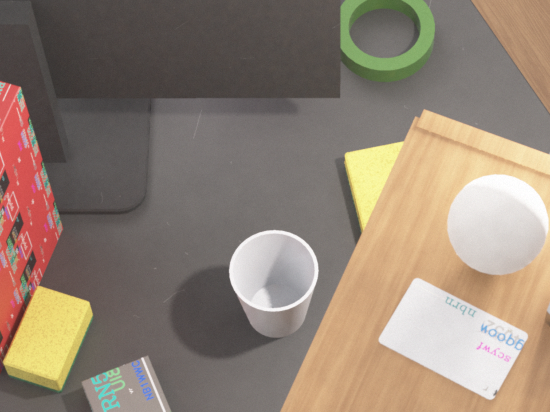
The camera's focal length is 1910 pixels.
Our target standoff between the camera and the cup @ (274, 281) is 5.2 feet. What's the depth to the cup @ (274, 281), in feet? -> 6.2 feet
